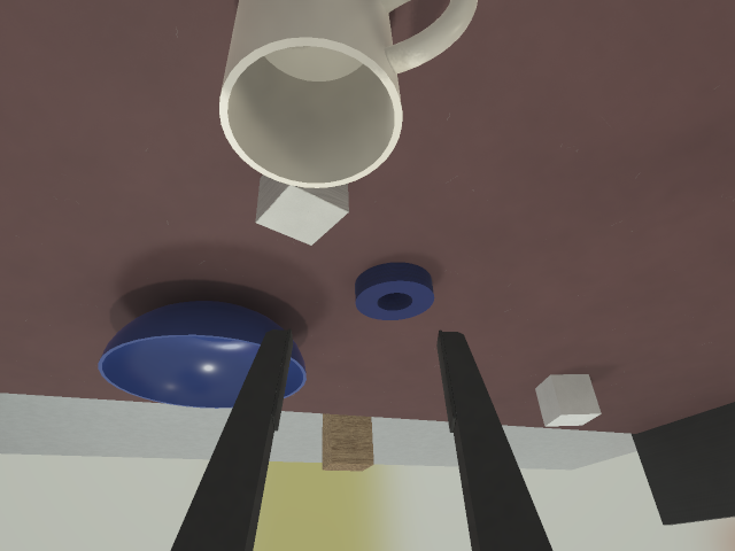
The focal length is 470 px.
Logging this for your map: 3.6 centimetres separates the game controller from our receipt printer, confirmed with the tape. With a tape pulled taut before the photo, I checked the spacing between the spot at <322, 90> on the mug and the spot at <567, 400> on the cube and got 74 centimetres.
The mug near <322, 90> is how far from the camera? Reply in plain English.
The depth of the mug near <322, 90> is 32.4 centimetres.
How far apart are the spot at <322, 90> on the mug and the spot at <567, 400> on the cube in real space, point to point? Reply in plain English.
The segment joining the spot at <322, 90> on the mug and the spot at <567, 400> on the cube has a length of 74 centimetres.
